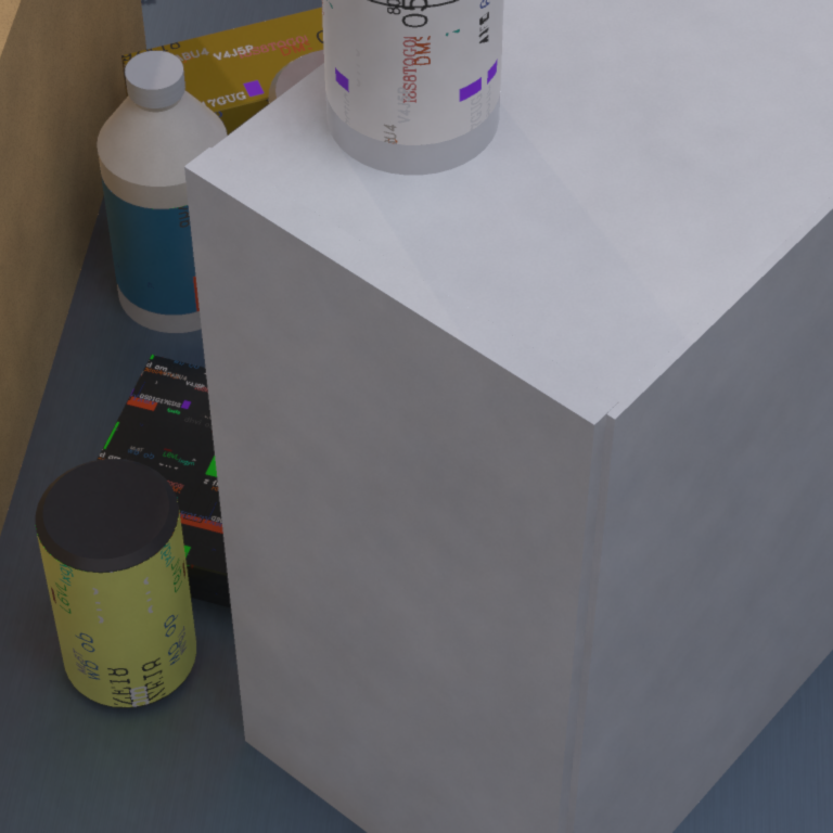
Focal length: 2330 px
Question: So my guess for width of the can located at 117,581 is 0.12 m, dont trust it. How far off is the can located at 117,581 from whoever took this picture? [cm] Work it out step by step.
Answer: Actual span ~ 6.4 cm
Endpoints: (50, 596), (185, 569)
Span in the image = sqrt((185 - 50)**2 + (596 - 569)**2) = 138 px
Depth = focal length * actual span / span in the image = 2330 * 6.4 / 138 = 108.1 cm
